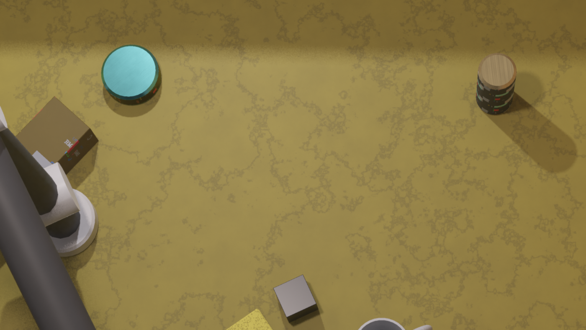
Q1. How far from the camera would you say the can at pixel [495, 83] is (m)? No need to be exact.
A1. approximately 2.5 metres

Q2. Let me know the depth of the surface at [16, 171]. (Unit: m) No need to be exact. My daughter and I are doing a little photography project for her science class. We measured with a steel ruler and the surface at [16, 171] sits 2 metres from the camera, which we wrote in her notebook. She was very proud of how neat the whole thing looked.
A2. 2 metres

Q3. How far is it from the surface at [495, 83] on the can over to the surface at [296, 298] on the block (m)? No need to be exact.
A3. approximately 0.4 metres

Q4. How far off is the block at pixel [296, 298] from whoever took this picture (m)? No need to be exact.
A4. approximately 2.5 metres

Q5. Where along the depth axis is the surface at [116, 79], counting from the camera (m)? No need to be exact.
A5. approximately 2.6 metres

